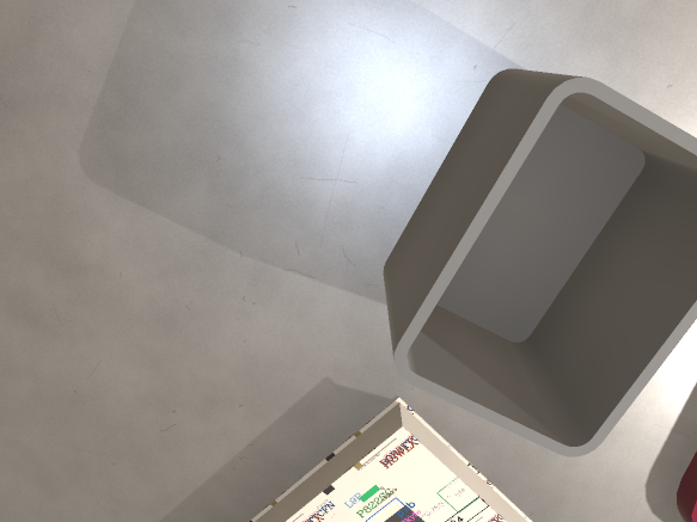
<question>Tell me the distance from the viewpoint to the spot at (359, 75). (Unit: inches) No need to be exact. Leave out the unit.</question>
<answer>10</answer>
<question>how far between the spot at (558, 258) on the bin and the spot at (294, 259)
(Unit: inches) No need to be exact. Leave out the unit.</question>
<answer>4</answer>
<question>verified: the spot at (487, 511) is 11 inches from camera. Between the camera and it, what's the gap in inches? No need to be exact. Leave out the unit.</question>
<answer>11</answer>
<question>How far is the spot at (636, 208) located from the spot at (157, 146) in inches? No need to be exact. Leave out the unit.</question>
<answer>7</answer>
